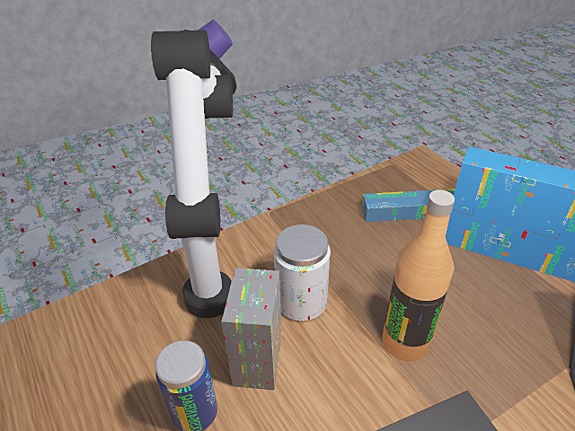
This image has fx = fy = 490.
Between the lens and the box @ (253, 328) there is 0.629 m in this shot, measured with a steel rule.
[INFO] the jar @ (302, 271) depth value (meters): 0.735
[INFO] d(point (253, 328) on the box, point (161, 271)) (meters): 0.345
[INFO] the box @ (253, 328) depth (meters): 0.629
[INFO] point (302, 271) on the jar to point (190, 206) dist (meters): 0.192
